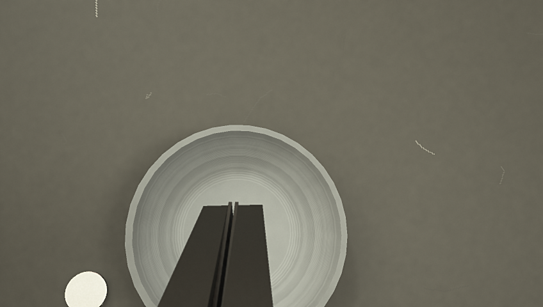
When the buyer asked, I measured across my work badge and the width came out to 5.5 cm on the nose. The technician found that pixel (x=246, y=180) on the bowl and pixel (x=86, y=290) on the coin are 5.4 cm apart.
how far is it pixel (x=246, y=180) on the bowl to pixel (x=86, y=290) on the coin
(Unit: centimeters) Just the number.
5.4
